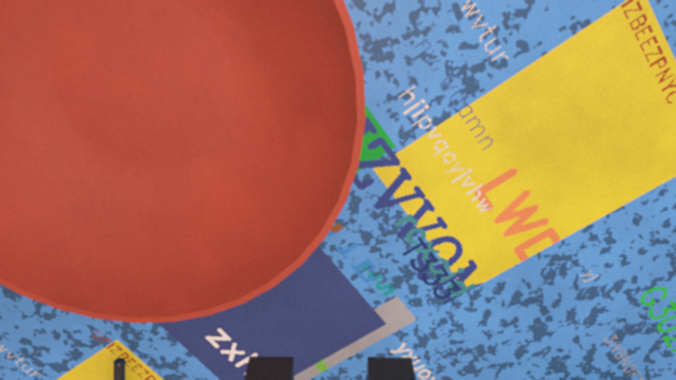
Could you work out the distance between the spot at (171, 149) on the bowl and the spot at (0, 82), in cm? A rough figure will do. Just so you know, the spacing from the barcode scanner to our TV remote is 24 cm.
It comes to 8 cm.
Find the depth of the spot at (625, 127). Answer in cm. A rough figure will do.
It's roughly 23 cm from the lens.
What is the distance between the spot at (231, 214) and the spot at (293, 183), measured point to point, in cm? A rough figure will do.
They're about 4 cm apart.
